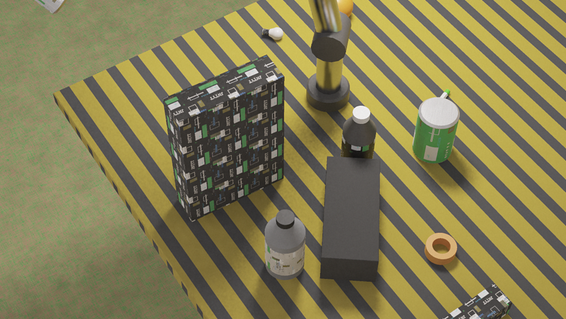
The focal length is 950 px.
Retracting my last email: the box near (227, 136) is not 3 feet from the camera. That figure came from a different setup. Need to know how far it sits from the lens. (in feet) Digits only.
5
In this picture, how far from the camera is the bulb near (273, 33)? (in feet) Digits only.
6
